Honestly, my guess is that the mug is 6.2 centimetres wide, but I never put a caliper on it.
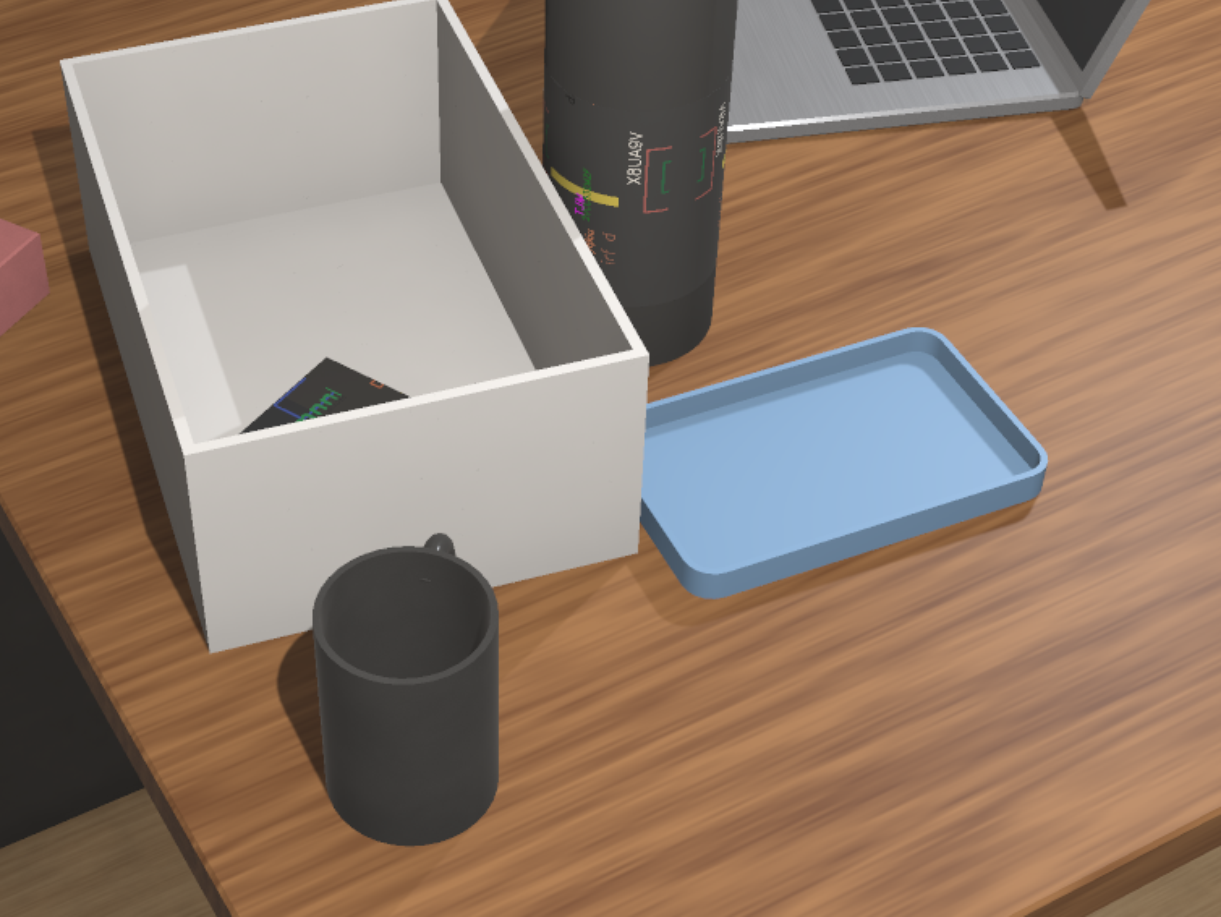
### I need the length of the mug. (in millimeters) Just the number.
121

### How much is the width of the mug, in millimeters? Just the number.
70

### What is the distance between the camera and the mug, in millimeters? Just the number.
856

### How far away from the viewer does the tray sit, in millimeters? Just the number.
1062

